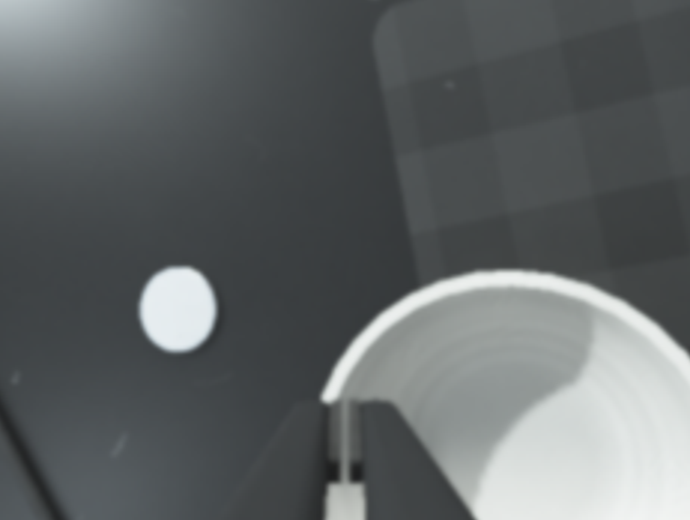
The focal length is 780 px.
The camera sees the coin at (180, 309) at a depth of 0.24 meters.
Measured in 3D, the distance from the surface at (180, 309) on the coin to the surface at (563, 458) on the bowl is 0.12 meters.
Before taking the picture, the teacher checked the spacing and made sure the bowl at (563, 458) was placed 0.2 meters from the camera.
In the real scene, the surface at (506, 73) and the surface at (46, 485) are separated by 0.19 meters, point to point.
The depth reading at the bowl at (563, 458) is 0.2 meters.
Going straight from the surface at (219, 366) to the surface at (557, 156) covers 0.11 meters.
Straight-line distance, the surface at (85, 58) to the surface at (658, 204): 0.18 meters.
